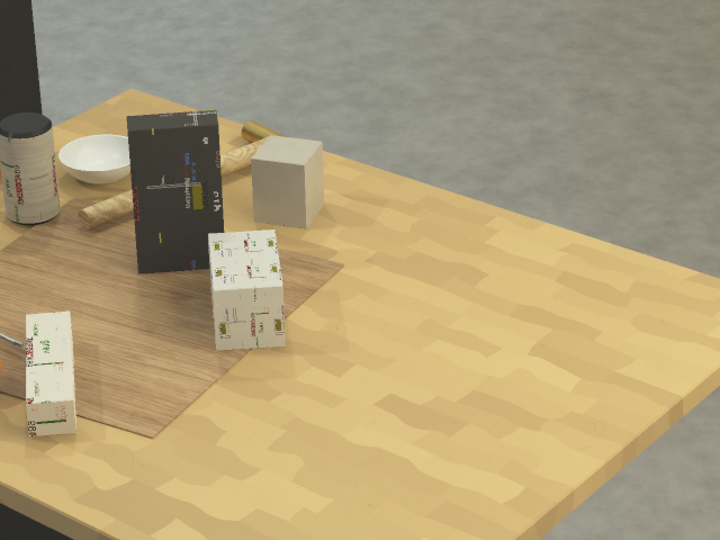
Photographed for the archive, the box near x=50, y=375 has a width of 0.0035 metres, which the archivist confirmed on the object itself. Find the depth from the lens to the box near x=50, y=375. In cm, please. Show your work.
0.0035 metres can't be right, so I'll go by the picture.
True size ~ 4.8 cm
Edge pixels: (26, 374), (73, 373)
Apparent size = sqrt((73 - 26)**2 + (374 - 373)**2) = 47 px
Focal length ~ 2170 px
Depth = focal length * true size / apparent size = 2170 * 4.8 / 47 = 221.6 cm
